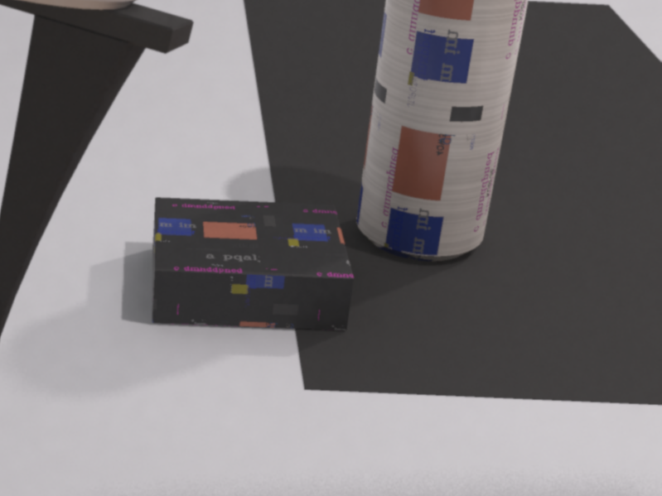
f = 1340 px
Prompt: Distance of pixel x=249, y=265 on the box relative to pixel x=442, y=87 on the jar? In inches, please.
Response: 4.7 inches

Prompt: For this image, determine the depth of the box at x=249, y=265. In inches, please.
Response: 22.7 inches

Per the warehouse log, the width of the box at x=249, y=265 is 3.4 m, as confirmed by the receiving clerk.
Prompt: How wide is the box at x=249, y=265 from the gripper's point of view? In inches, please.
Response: That 3.4 m doesn't fit this picture. I'd estimate 3.4 inches.

